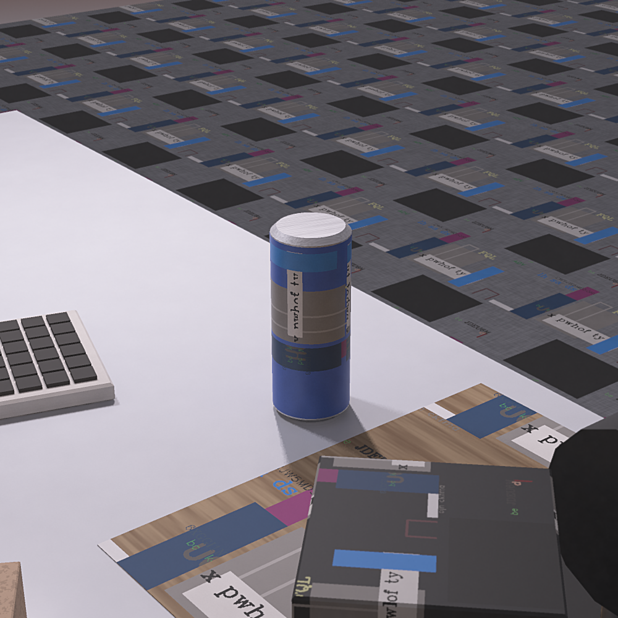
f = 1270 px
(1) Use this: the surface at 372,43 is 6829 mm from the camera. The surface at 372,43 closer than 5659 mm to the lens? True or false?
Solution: False.
